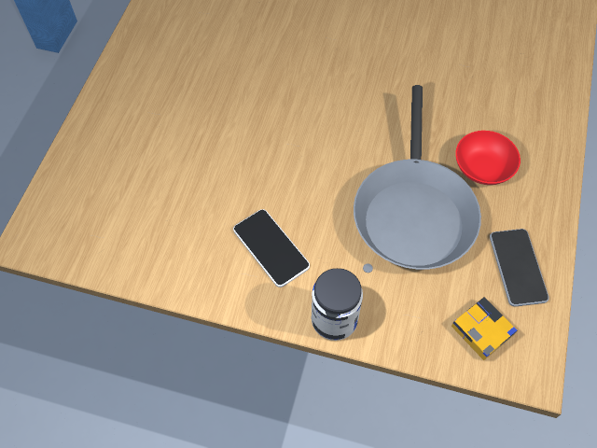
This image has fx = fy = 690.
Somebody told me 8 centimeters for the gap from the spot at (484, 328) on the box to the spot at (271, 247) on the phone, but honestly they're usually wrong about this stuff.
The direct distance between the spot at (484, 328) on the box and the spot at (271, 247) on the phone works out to 41 centimeters.
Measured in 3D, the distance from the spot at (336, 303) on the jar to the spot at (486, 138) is 53 centimeters.
